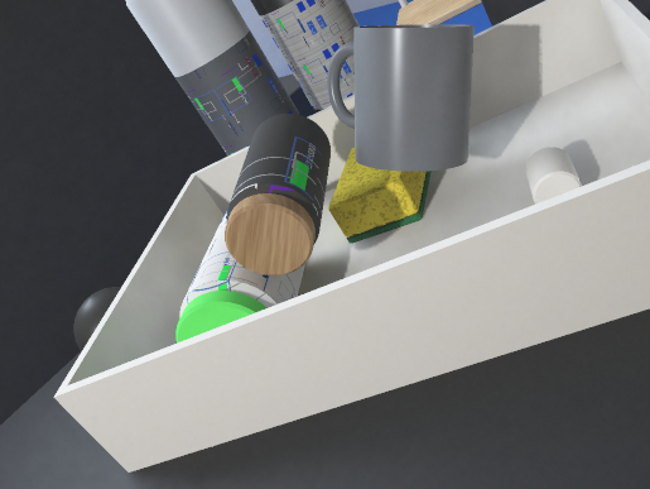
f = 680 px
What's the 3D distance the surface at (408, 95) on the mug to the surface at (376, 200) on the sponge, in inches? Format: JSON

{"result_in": 3.6}

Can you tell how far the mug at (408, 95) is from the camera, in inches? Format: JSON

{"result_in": 17.6}

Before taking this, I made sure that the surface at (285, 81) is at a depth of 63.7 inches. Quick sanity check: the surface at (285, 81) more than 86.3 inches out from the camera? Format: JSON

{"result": false}

